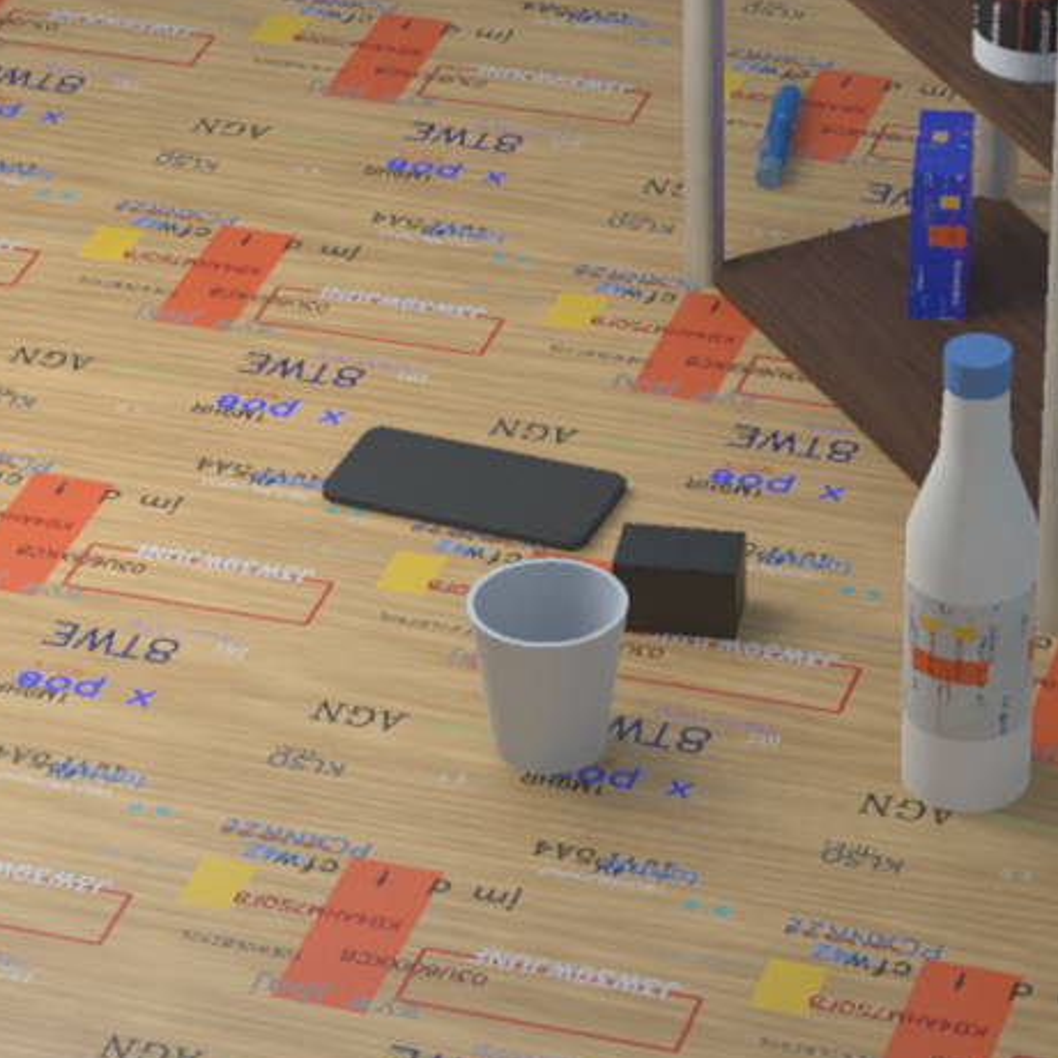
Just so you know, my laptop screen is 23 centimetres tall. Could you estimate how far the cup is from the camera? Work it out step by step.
Actual size ≈ 6.4 cm
Edge pixels: (479, 667), (617, 667)
Size in the image = 617 − 479 = 138 px
Focal length ≈ 5130 px
Distance = focal length × actual size ÷ size in the image = 5130 × 6.4 ÷ 138 = 237.9 cm
